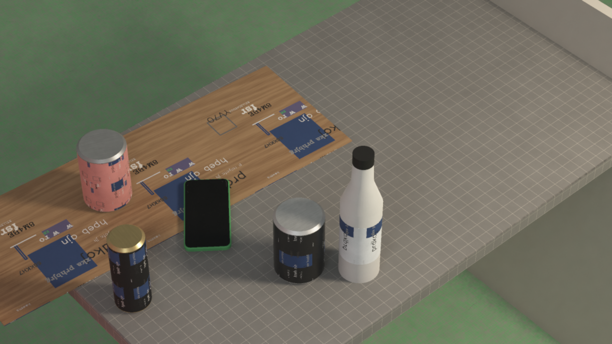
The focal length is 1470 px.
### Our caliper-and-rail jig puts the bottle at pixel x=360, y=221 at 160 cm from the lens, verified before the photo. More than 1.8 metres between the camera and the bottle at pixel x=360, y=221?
No.

